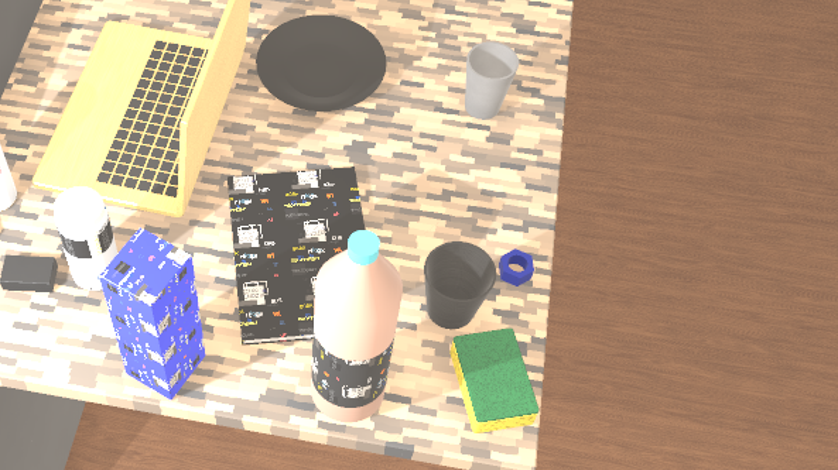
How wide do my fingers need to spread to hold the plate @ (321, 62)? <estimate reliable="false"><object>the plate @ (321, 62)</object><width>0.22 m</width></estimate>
0.18 m.
